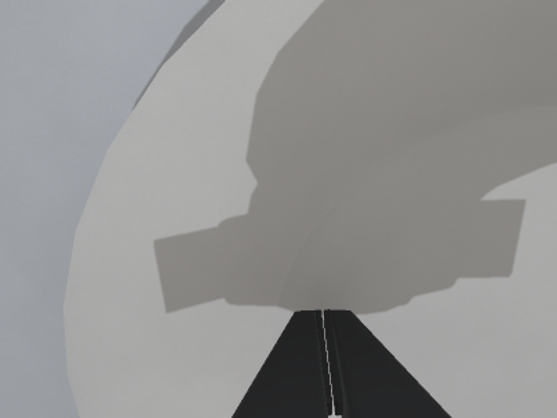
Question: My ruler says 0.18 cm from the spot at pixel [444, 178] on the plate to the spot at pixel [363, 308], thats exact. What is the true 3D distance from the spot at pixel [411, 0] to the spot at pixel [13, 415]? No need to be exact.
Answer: That's roughly 18 cm.

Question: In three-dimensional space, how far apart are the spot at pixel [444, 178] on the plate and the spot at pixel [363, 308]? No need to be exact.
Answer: 0.18 cm can't be right. It looks like about 5 cm.

